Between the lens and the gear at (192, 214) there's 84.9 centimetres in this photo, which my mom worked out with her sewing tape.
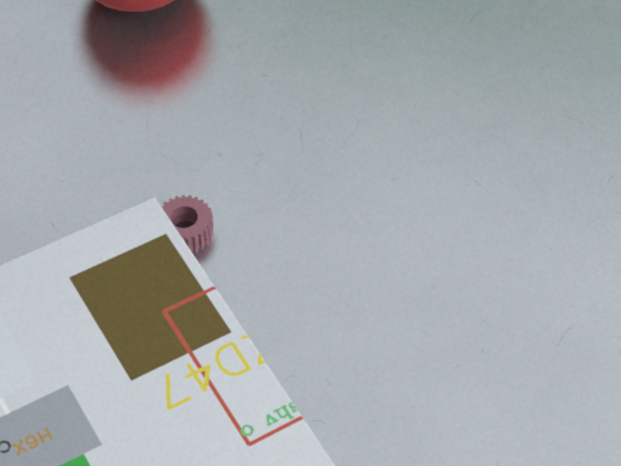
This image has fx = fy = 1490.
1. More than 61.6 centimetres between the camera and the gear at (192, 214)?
Yes
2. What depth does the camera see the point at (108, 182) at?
Roughly 87.2 centimetres
